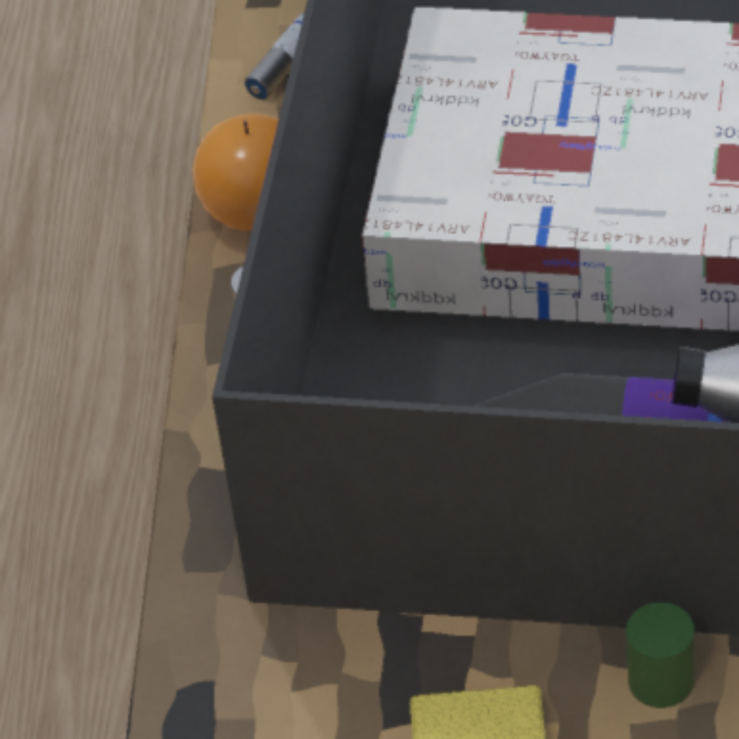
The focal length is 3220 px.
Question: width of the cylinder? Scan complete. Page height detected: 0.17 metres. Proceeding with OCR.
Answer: 0.03 metres

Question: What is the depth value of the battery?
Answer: 1.97 metres

